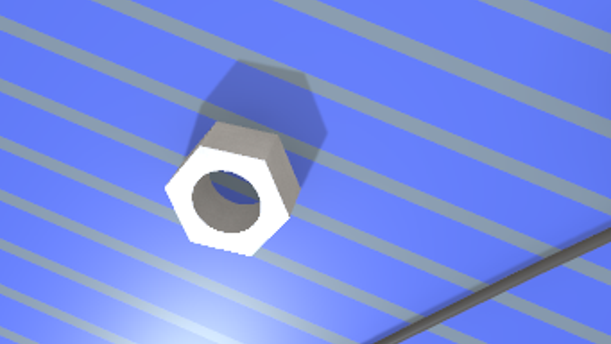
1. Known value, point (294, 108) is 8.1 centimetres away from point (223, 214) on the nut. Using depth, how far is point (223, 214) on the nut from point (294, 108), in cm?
8.1 cm
